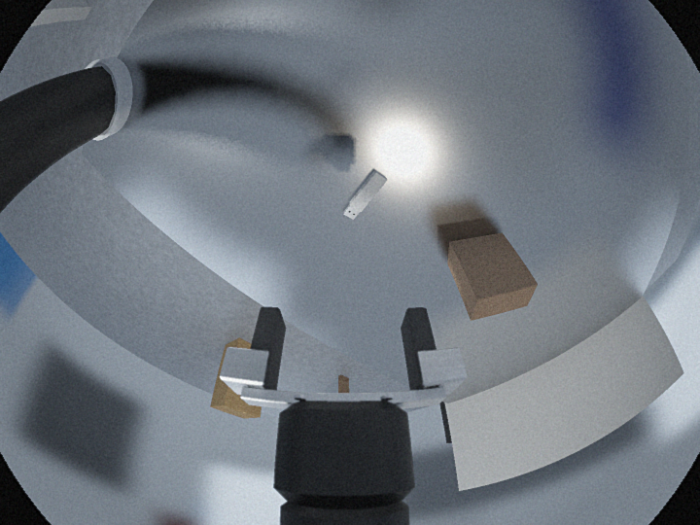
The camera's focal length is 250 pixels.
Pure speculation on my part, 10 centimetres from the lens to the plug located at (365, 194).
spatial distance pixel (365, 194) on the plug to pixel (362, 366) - 255 centimetres.
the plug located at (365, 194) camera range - 22 centimetres.
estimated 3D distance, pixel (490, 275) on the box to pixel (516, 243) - 10 centimetres.
